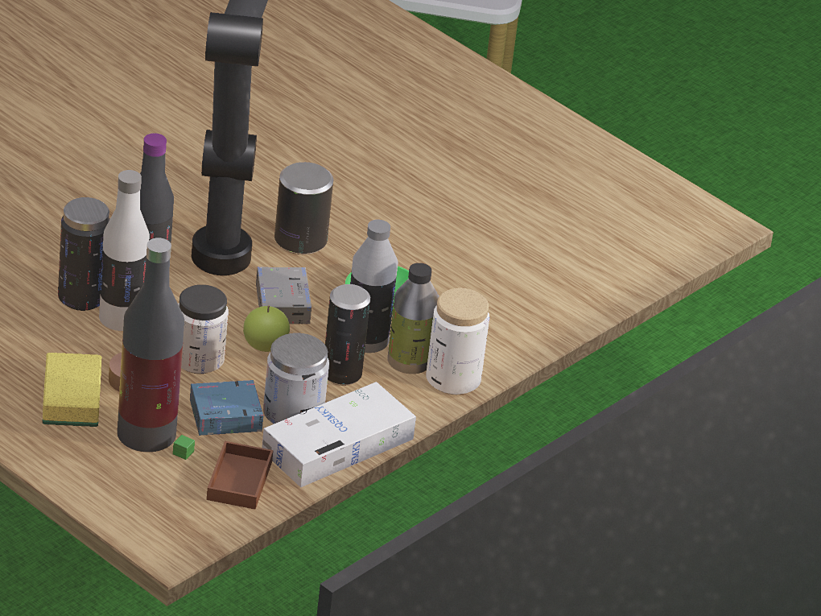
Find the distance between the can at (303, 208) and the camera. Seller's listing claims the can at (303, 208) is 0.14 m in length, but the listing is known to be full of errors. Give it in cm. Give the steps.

Real size ≈ 12.8 cm
Endpoints: (299, 254), (308, 162)
Size in pixels = √((308 - 299)² + (254 - 162)²) = 92 px
Focal length ≈ 3610 px
Depth = focal length · real size / size in pixels = 3610 · 12.8 / 92 = 502.3 cm
